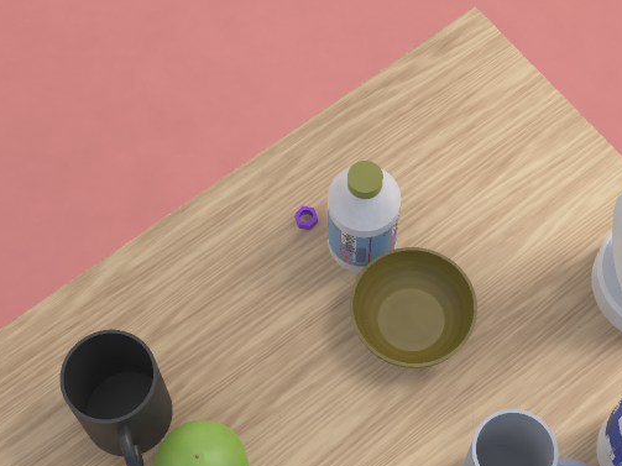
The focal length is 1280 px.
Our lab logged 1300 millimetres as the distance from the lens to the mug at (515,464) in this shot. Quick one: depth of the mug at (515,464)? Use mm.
1300 millimetres
